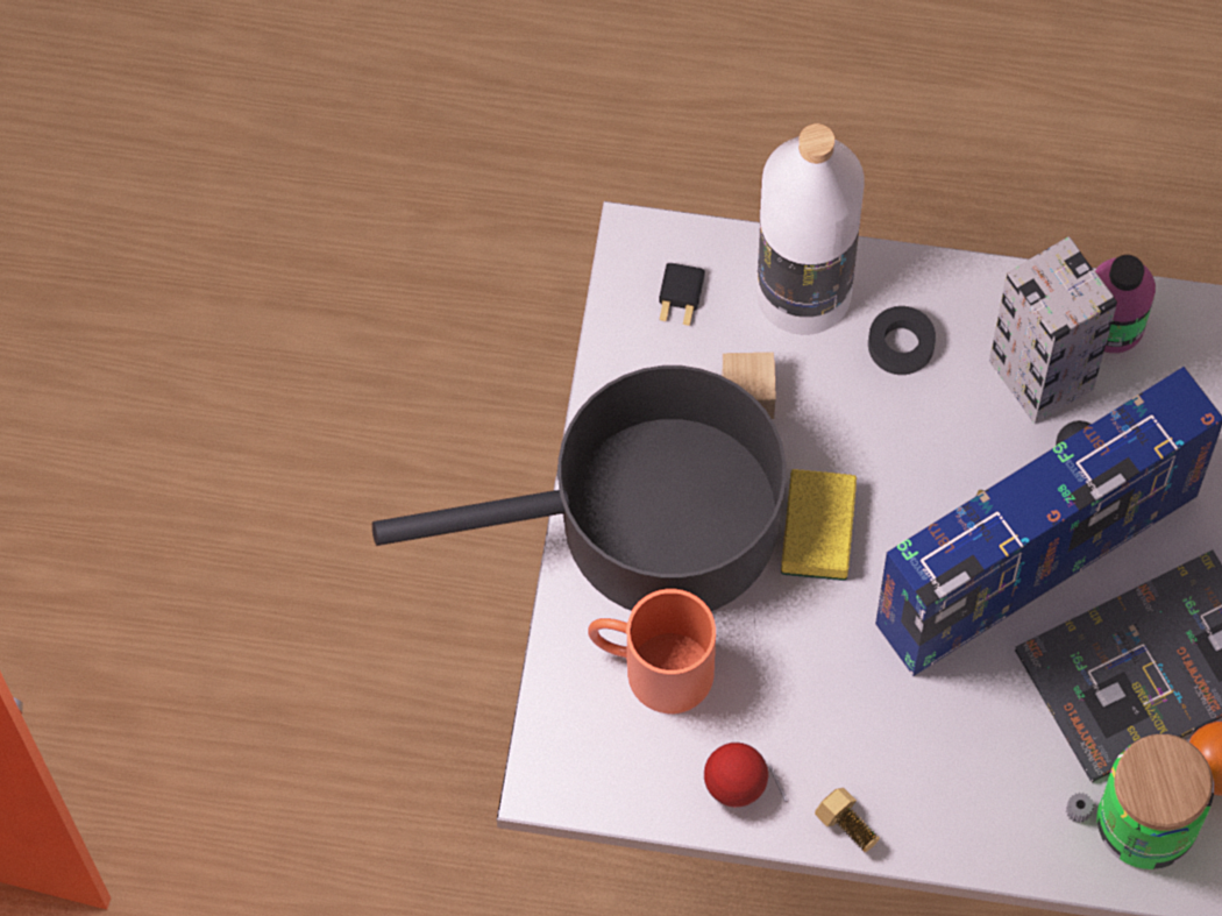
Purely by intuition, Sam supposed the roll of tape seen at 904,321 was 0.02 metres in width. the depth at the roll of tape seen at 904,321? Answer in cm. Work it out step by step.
True span ≈ 6.0 cm
Endpoints: (868, 341), (935, 341)
Span in pixels = 935 − 868 = 67 px
Focal length ≈ 3870 px
Distance from the camera = focal length × true span / span in pixels = 3870 × 6.0 / 67 = 346.6 cm
